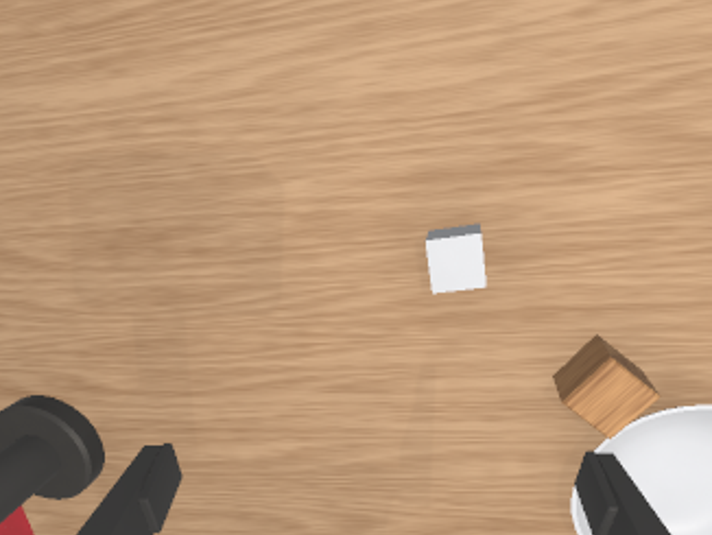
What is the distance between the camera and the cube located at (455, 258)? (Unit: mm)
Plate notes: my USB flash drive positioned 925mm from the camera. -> 301mm
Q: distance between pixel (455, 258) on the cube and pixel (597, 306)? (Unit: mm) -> 100mm
